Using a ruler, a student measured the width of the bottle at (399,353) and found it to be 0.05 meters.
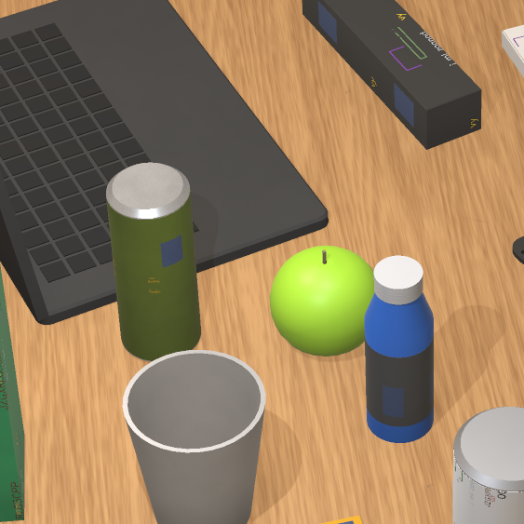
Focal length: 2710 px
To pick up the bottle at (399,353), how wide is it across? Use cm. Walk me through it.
True size ≈ 5.0 cm (given)
Answer: 5.0 cm
